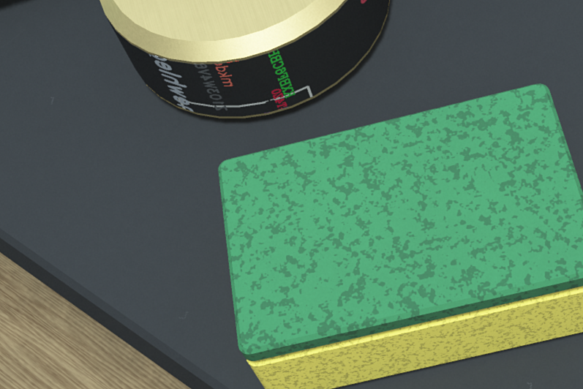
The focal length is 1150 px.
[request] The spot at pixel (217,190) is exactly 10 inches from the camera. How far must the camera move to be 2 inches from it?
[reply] It works out to 8 inches.
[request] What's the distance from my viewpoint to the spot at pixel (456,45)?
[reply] Depth: 10 inches.
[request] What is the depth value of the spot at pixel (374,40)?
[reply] That's 10 inches.
